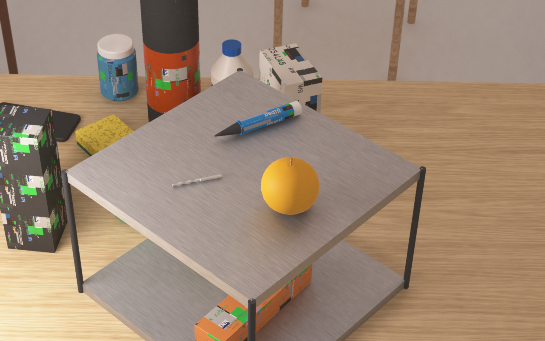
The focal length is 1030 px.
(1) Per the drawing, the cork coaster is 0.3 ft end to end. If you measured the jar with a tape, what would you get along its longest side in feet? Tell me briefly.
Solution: I'd put the jar at 0.4 ft.
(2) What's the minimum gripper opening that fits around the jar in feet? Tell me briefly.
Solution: Just about 0.2 ft.
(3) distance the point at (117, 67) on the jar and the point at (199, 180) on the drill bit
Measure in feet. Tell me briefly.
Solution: Looks like 1.6 ft.
